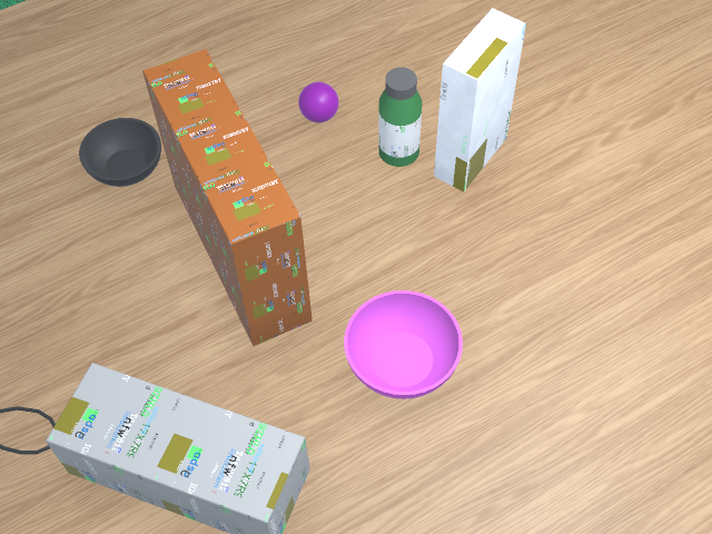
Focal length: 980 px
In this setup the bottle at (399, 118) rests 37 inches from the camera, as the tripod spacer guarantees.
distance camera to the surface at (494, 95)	35.8 inches
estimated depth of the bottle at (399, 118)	37 inches
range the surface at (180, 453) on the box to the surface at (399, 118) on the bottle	15 inches
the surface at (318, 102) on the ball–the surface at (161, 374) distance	12.6 inches
